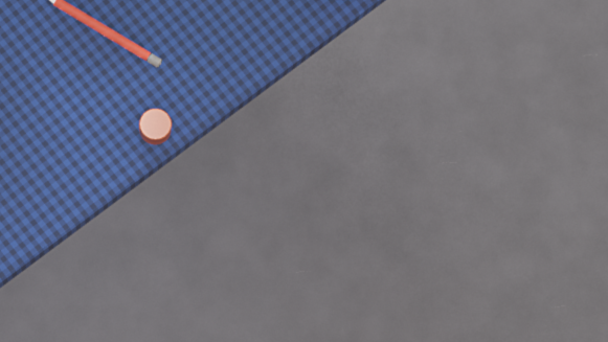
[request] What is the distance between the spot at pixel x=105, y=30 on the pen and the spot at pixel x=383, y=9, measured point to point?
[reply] About 0.94 meters apart.
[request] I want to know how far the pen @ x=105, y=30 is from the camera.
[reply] Maybe 2.47 meters.
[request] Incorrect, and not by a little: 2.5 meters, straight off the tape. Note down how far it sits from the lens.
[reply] From what you told me, 2.5 meters.
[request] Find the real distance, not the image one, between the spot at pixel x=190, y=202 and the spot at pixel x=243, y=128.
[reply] It comes to 0.11 meters.
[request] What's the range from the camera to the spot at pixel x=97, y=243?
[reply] 3.33 meters.
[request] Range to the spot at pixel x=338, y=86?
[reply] It's 3.38 meters away.
